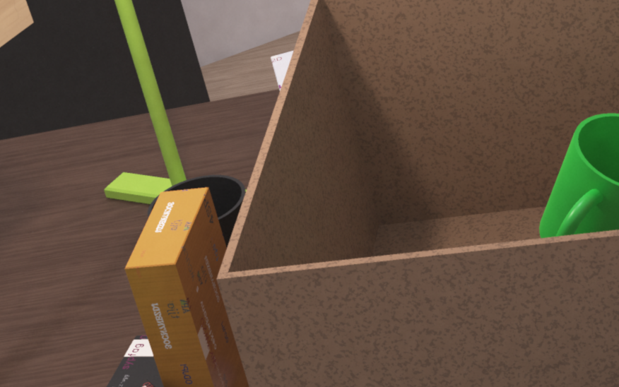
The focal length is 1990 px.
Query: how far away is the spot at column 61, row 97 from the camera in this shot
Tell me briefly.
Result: Around 312 cm.
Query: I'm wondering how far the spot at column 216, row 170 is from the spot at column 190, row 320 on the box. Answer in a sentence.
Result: The distance is about 44 cm.
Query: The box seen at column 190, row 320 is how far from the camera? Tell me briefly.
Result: Looks like 138 cm.
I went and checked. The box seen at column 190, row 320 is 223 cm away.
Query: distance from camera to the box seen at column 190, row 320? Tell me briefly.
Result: 223 cm from the camera.
